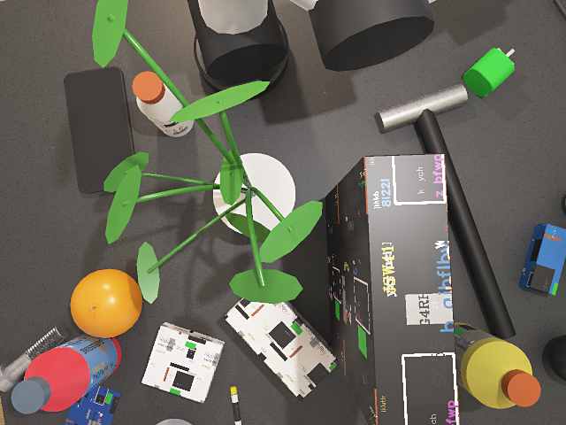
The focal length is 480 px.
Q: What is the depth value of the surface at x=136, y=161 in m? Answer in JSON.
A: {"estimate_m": 0.458}
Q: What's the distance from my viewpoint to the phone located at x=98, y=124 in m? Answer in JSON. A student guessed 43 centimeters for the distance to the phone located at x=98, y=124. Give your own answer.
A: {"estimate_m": 0.606}
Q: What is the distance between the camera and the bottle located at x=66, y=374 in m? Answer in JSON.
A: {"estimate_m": 0.469}
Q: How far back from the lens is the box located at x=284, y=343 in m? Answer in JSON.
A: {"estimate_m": 0.536}
